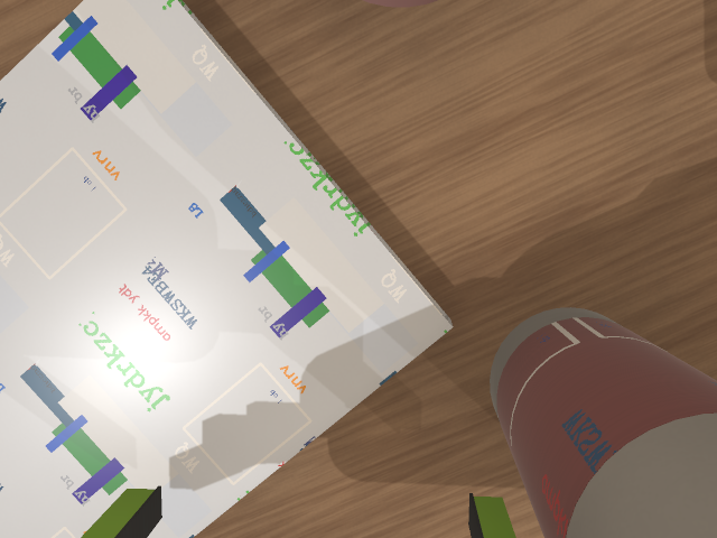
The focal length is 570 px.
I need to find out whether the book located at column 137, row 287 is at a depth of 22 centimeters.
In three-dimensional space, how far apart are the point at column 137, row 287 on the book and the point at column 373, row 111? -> 8.2 centimeters
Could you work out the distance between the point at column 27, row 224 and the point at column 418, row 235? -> 10.7 centimeters
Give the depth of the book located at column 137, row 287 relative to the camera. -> 16 centimeters
